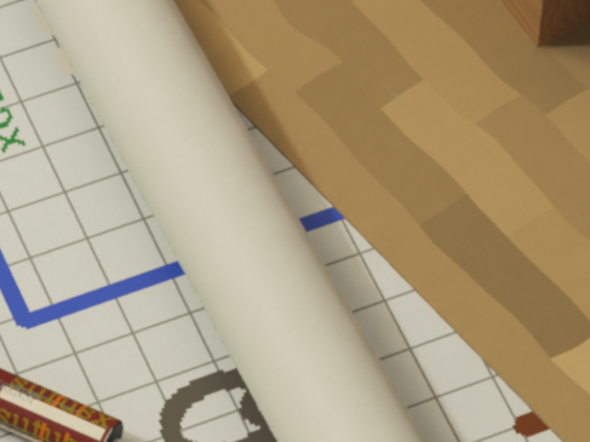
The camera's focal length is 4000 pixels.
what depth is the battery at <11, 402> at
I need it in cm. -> 76.8 cm
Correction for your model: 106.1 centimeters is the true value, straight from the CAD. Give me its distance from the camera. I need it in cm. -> 106.1 cm
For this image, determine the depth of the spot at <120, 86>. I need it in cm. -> 109.7 cm
